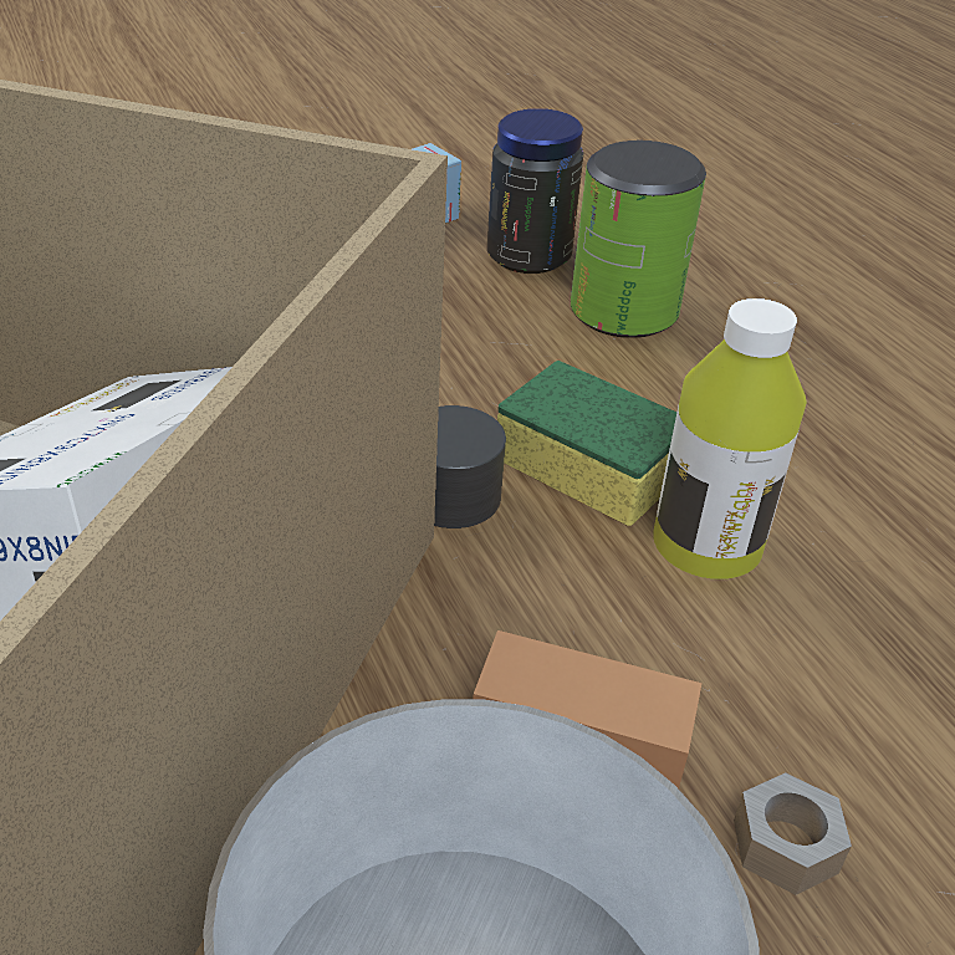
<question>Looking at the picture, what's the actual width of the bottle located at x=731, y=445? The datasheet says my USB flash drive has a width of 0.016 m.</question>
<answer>Approximately 0.056 m.</answer>
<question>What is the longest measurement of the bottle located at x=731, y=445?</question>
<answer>Approximately 0.147 m.</answer>
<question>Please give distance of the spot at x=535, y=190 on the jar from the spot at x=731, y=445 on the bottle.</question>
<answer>Approximately 0.312 m.</answer>
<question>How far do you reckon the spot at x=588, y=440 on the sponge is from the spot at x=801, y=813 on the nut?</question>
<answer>Approximately 0.224 m.</answer>
